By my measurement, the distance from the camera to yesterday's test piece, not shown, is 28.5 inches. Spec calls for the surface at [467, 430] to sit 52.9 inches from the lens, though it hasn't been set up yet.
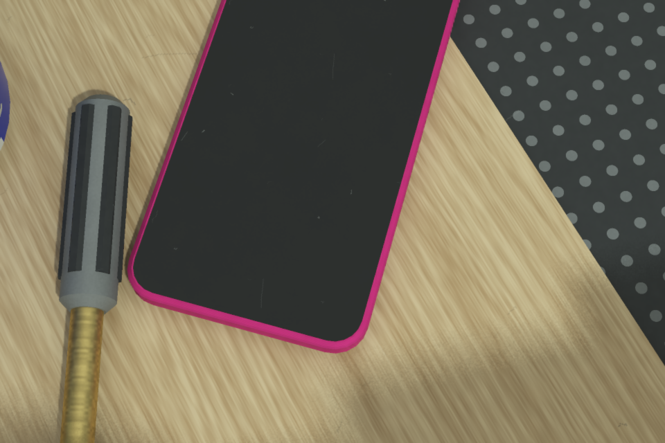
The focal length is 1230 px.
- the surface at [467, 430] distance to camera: 14.4 inches.
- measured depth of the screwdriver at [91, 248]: 14.4 inches.
